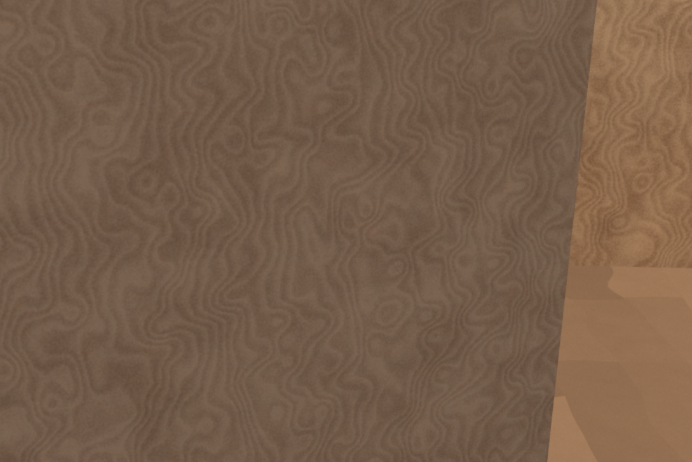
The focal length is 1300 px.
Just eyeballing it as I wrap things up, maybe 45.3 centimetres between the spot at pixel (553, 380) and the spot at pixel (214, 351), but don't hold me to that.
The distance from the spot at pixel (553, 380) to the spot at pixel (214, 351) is 12.1 centimetres.
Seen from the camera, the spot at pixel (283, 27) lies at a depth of 32.1 centimetres.
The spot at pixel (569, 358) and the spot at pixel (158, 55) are 67.3 centimetres apart.
